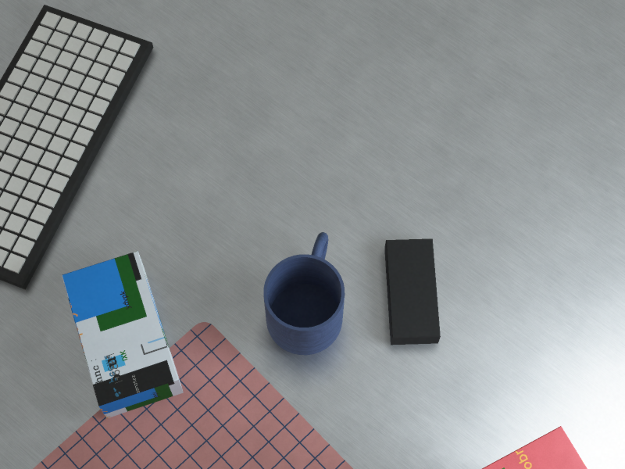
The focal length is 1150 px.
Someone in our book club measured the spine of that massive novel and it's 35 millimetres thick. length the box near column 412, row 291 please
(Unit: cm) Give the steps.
Distance from the camera ≈ 112.0 cm
Opposite edges: (409, 239), (415, 343)
Span in the image = √((415 - 409)² + (343 - 239)²) = 104 px
Physical span = distance from the camera · span in the image / focal length = 112.0 · 104 / 1150 = 10.1 cm
